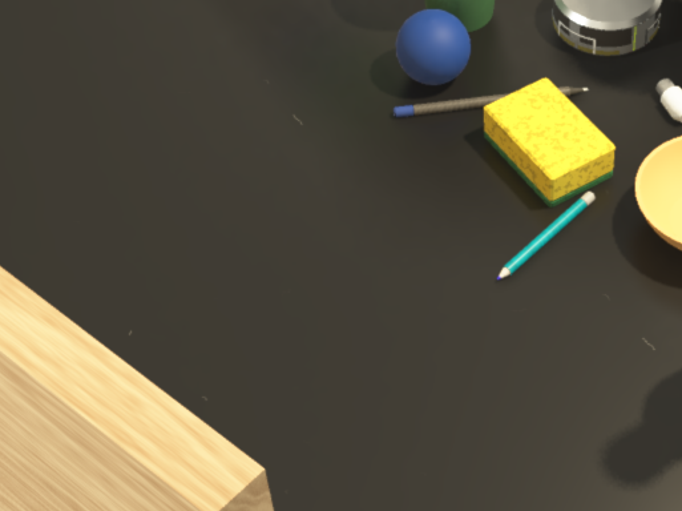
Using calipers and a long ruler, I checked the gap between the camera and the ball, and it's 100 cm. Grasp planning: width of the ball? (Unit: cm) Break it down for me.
Depth = 100.0 cm, as given
Edges: (396, 47), (469, 47)
Size in pixels = 469 - 396 = 73 px
Focal length ≈ 1610 px
Physical size = depth · size in pixels / focal length = 100.0 · 73 / 1610 = 4.5 cm
